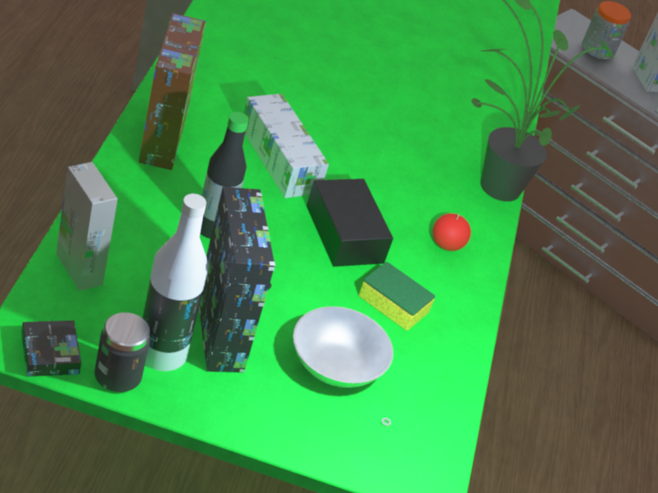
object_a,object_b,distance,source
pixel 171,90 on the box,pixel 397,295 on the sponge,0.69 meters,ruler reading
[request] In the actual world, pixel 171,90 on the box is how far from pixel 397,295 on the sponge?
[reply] 0.69 meters
